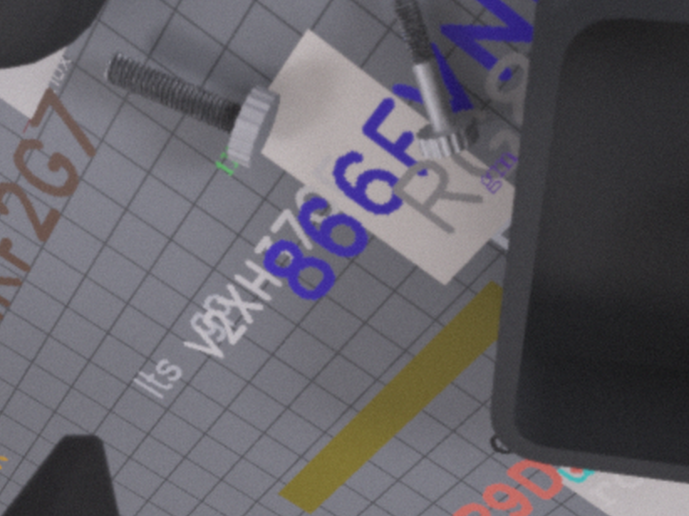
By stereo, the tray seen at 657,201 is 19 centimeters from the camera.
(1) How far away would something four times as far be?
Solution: 76 centimeters
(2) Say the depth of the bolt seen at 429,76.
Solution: 18.3 centimeters
